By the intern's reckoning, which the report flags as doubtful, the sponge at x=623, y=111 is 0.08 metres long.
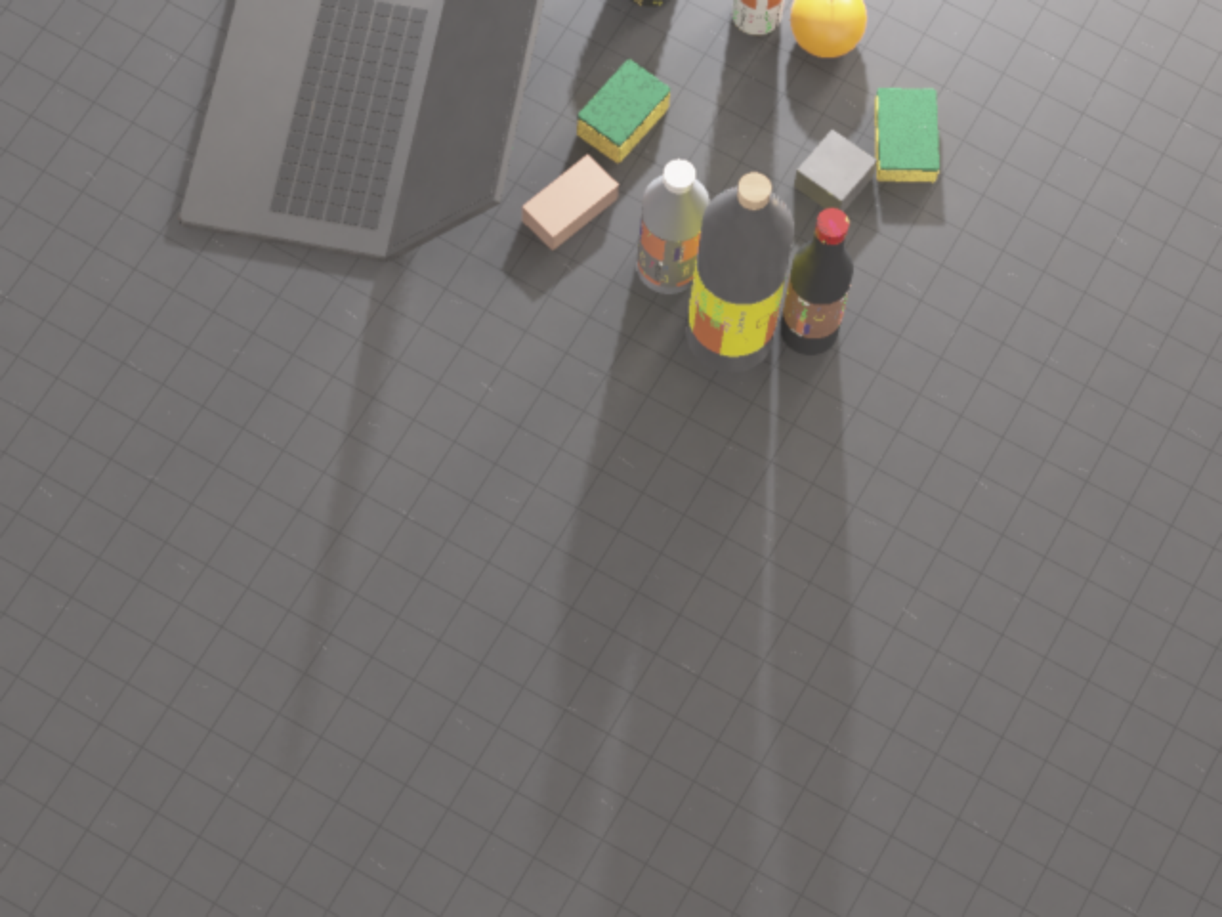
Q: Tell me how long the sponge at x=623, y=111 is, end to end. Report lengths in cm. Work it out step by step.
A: Depth ≈ 324.9 cm
Edges: (593, 144), (653, 77)
Apparent size = √((653 - 593)² + (144 - 77)²) = 90 px
Focal length ≈ 3150 px
True size = depth · apparent size / focal length = 324.9 · 90 / 3150 = 9.3 cm
